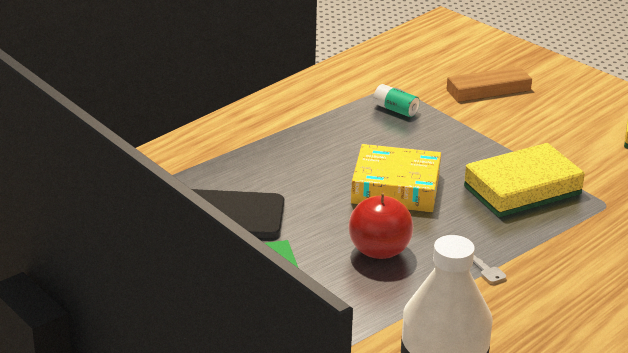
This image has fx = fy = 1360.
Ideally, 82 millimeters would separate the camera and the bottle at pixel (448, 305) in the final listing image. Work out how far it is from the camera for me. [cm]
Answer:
It's 101.8 centimetres away.
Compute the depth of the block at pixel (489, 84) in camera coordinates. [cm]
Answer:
About 165.1 centimetres from the camera.
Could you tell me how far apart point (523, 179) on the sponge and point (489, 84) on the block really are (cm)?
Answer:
Close to 23.2 centimetres.
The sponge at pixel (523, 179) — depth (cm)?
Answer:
145 centimetres.
